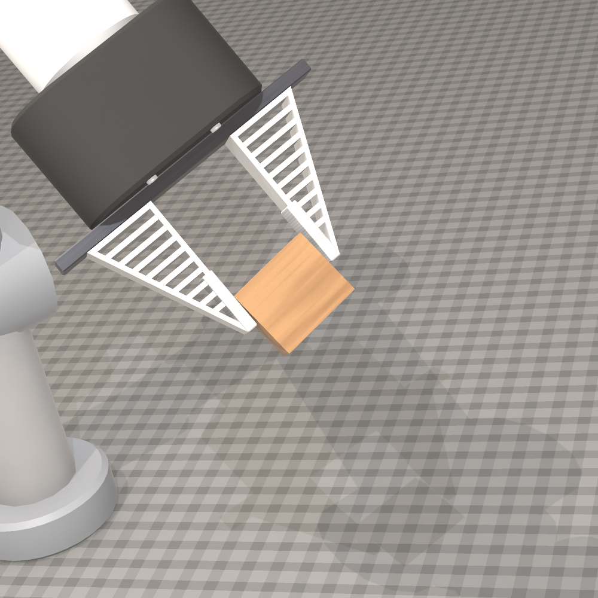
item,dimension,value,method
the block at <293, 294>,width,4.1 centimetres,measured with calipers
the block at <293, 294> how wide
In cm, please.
4.1 cm wide.

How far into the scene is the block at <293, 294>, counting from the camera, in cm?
The camera is 61.5 cm from the block at <293, 294>.

